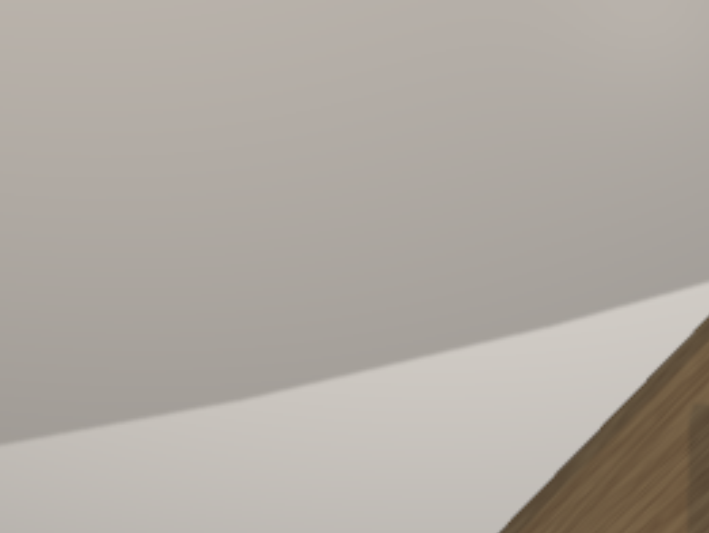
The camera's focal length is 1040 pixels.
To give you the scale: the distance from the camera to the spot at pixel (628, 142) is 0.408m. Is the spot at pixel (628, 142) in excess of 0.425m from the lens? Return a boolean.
false

